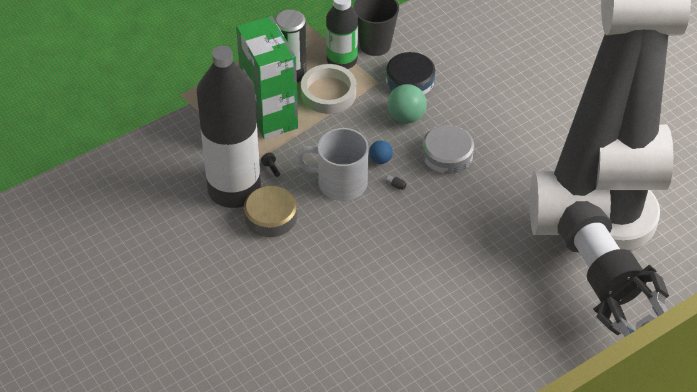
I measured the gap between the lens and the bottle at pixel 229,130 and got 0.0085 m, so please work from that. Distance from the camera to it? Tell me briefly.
That 0.0085 m doesn't fit this picture. I'd estimate 2.17 m.

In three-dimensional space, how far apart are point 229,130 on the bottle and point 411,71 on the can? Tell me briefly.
About 0.43 m, straight-line.

